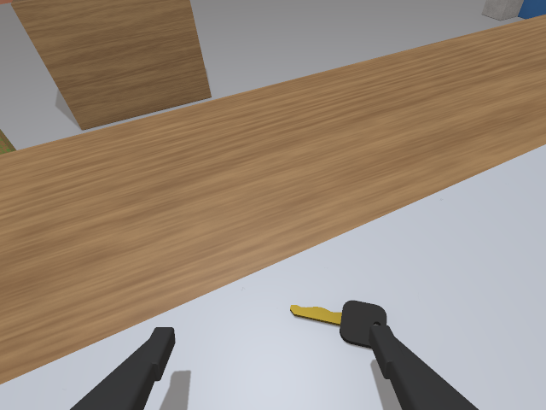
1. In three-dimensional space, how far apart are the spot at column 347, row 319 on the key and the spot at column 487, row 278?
8.8 centimeters
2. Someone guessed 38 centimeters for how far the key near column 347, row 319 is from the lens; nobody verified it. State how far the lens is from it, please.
18 centimeters
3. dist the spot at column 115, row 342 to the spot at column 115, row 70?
149.9 centimeters
